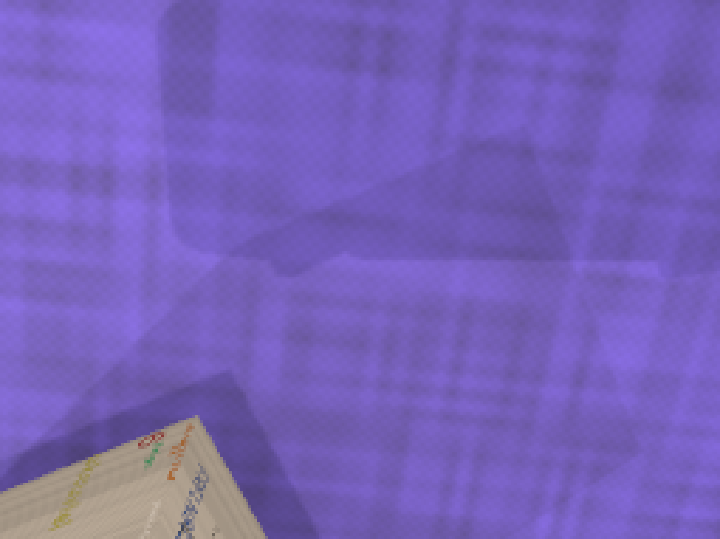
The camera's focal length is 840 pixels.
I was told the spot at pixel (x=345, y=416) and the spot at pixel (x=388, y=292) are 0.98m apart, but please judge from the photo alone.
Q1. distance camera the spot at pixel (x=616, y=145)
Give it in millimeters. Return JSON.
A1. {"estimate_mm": 145}

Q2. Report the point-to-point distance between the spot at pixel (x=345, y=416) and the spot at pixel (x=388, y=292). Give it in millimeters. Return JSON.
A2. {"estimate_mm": 27}

